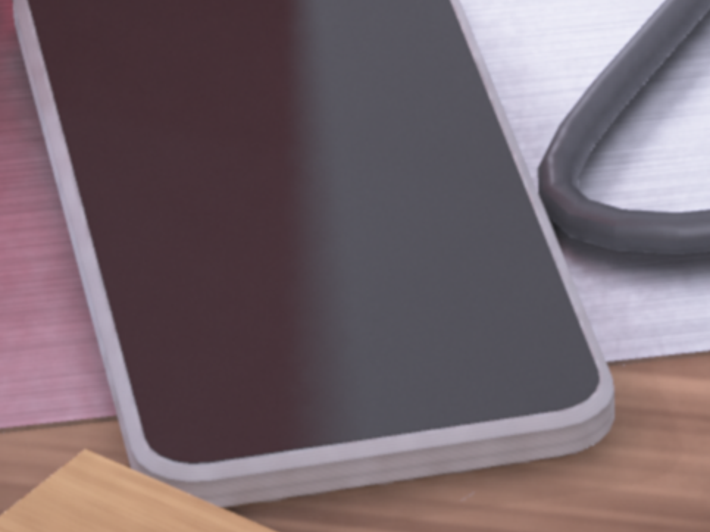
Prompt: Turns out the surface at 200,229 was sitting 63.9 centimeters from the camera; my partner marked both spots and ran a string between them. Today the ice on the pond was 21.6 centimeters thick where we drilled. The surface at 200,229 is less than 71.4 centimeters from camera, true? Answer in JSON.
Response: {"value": true}

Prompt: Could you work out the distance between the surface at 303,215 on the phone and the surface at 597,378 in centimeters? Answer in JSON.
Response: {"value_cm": 5.1}

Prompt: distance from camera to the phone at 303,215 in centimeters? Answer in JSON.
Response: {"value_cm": 64.1}

